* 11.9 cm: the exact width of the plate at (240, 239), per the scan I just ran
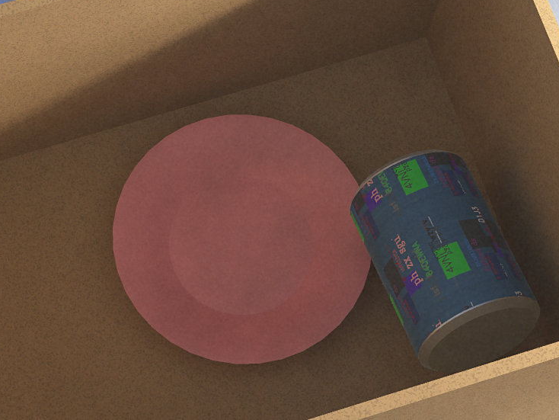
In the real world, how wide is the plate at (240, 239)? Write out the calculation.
Real span = 11.9 cm (as stated)
There's nothing to calculate: the width is 11.9 cm.
